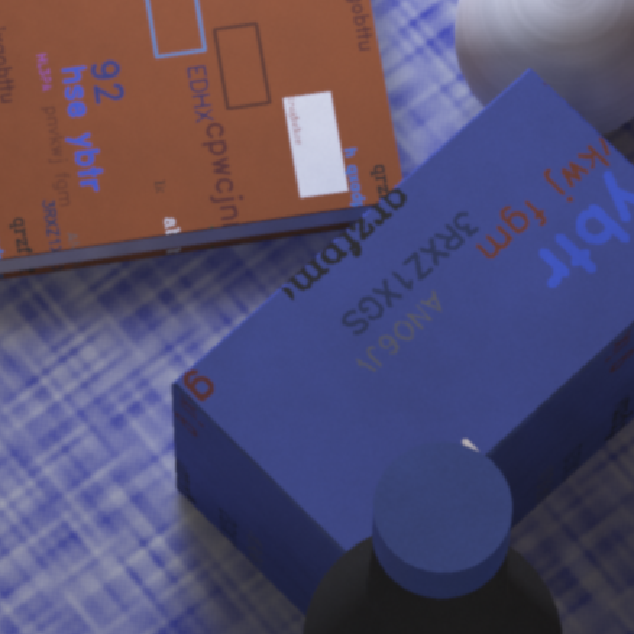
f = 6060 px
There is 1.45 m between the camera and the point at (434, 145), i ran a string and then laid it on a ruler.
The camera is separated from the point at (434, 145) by 1.45 m.
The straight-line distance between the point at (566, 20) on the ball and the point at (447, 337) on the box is 0.09 m.
